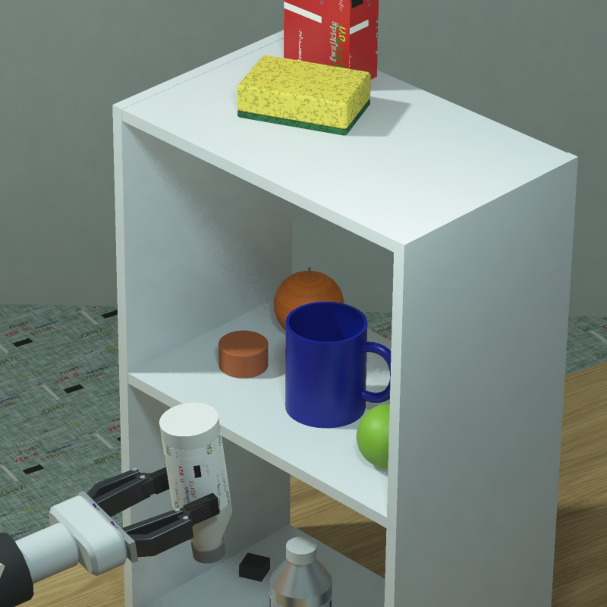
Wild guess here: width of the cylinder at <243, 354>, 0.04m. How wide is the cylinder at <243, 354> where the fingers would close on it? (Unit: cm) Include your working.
Distance ~ 309.1 cm
Edges: (218, 354), (268, 354)
Size in pixels = 268 - 218 = 50 px
Focal length ~ 3180 px
Physical size = distance * size in pixels / focal length = 309.1 * 50 / 3180 = 4.9 cm
